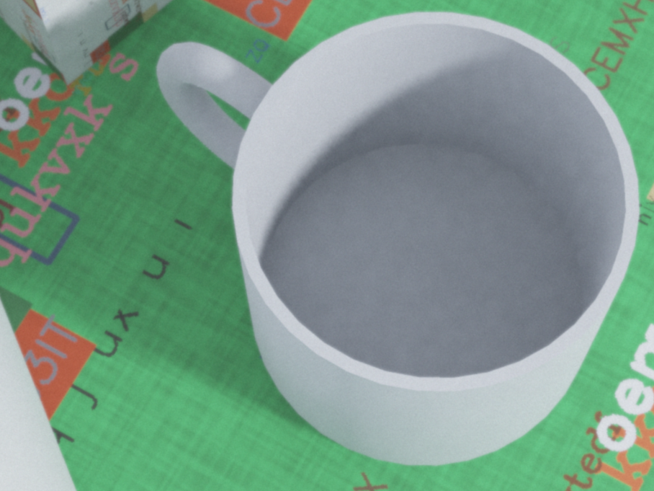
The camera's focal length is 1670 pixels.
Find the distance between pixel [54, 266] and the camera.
Around 45.2 cm
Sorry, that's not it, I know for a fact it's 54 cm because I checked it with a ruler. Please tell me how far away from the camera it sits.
54 cm
